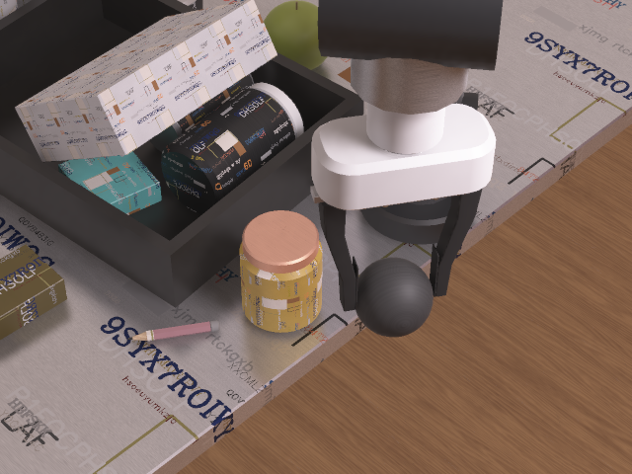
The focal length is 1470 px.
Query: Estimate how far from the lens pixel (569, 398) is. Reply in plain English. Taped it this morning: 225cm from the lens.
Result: I'll go with the given 225cm.
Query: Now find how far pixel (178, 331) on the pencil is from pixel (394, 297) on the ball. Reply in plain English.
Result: It comes to 45cm.
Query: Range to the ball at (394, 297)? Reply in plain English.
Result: It's 101cm away.
